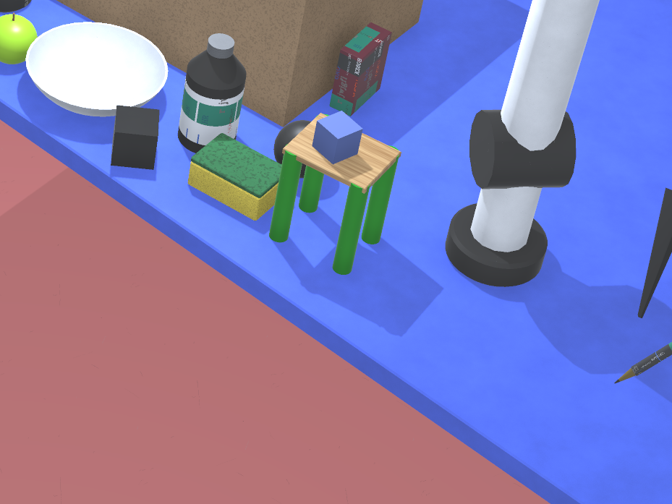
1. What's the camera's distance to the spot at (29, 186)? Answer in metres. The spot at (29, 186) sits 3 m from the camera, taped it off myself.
3
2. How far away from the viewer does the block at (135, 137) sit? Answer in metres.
2.01
